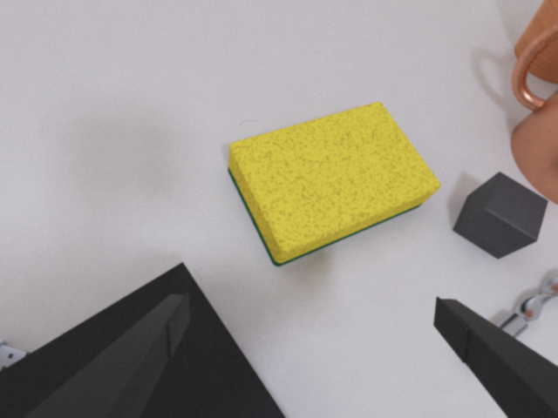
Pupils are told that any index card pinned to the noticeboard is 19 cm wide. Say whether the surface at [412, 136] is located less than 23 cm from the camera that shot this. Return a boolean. false
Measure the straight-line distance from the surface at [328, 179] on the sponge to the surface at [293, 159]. They're about 2 cm apart.
